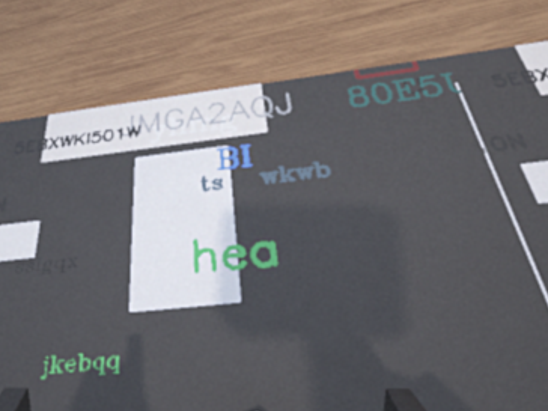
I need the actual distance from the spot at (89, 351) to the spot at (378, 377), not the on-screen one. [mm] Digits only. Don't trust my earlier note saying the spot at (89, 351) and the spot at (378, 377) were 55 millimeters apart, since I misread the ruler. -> 147
